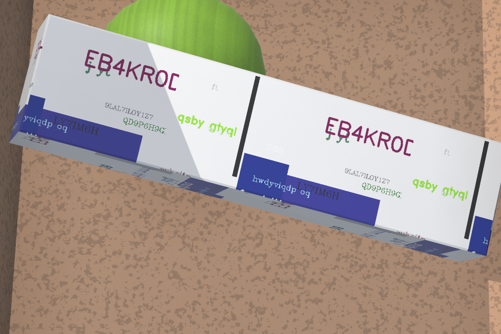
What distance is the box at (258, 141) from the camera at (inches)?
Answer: 30.2 inches.
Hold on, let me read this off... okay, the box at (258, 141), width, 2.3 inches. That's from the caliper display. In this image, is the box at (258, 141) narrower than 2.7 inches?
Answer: Yes.
